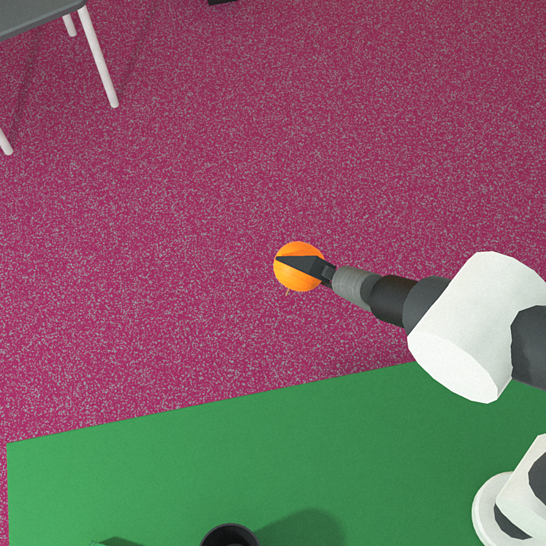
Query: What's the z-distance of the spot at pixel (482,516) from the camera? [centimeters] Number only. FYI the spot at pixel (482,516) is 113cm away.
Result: 113
